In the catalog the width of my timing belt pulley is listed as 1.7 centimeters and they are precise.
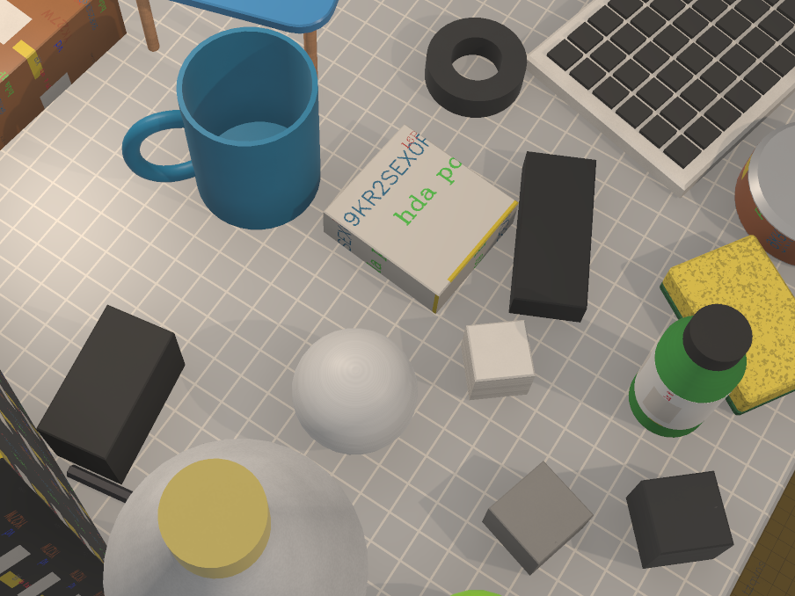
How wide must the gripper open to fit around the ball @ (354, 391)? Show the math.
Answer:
Depth: about 61.4 cm
Opposite edges: (292, 391), (417, 391)
Apparent span = 417 - 292 = 125 px
Focal length: about 1190 px
Real span = depth * apparent span / focal length = 61.4 * 125 / 1190 = 6.4 cm
